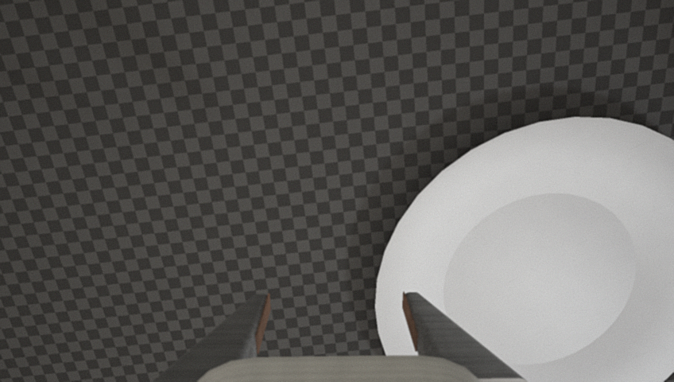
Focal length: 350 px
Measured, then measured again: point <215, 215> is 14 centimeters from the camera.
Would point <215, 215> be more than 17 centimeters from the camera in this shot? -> no
